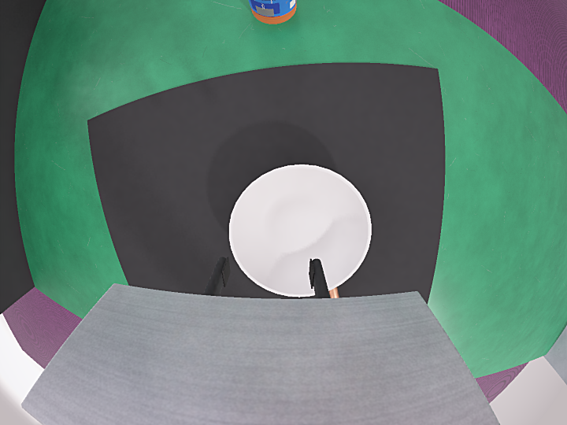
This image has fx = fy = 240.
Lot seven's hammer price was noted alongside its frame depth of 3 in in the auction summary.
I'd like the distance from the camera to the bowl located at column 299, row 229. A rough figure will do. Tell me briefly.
The distance between the lens and the bowl located at column 299, row 229 is 9 in.
